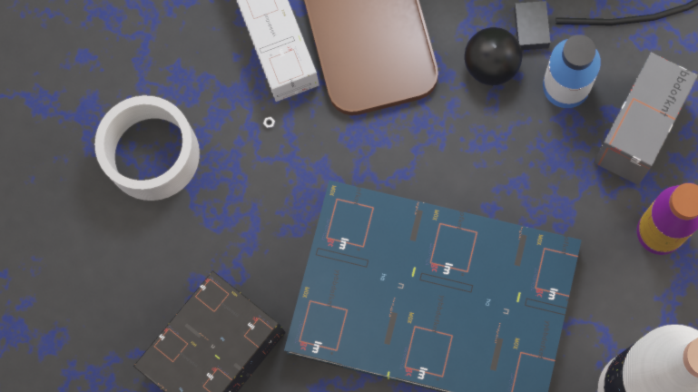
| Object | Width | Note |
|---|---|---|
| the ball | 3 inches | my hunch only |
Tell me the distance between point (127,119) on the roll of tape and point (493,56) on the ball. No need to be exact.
14 inches

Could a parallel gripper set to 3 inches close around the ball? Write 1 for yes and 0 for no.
1

